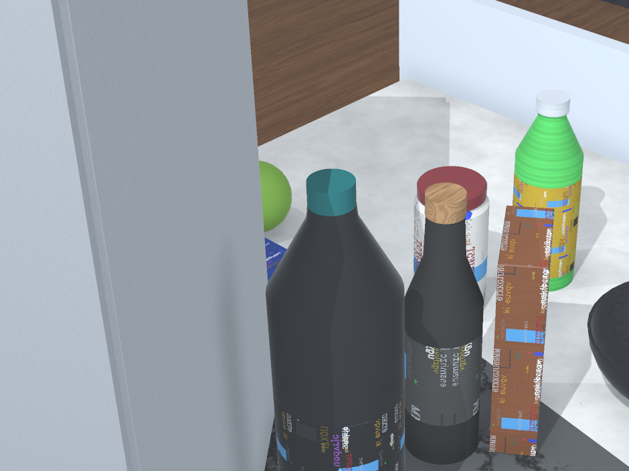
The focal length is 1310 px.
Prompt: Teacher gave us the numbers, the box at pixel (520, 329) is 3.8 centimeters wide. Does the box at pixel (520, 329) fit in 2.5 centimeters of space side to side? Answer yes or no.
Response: No.

